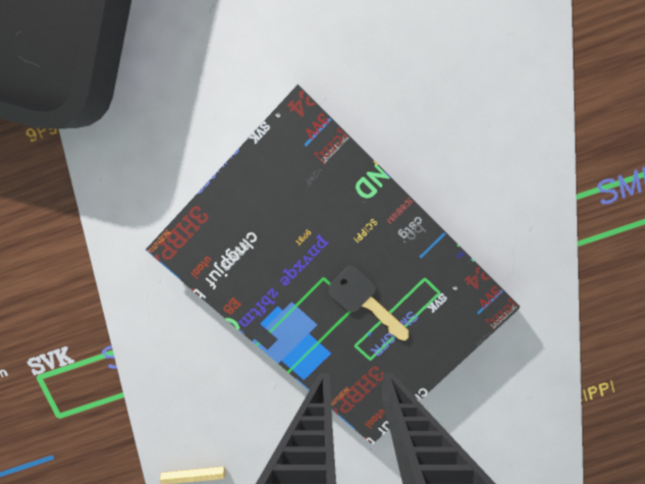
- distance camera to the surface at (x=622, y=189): 30.1cm.
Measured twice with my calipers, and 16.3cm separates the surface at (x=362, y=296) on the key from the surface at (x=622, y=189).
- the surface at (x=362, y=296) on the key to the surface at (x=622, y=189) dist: 16.3cm.
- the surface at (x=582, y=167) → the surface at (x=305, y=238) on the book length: 16.3cm.
